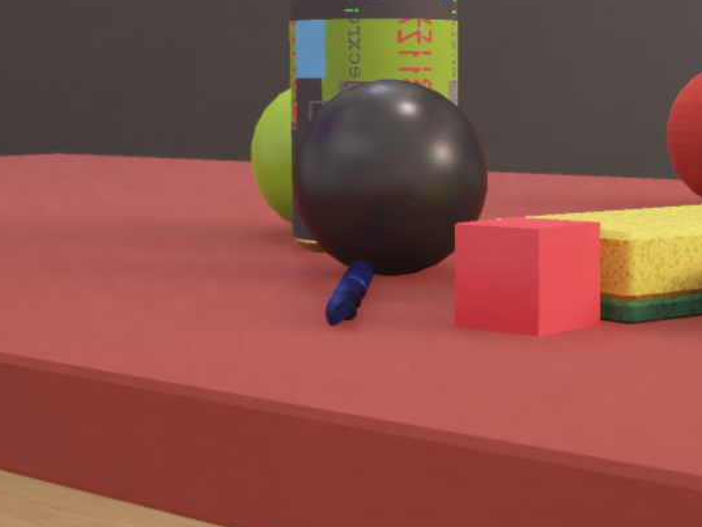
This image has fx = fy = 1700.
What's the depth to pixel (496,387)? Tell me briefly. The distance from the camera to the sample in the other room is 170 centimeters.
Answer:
Around 36.9 centimeters.
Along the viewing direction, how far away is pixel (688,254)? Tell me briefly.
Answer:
46.9 centimeters or so.
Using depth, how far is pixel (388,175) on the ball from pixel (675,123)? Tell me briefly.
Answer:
Looks like 35.5 centimeters.
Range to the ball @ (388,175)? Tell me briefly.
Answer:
About 54.5 centimeters from the camera.
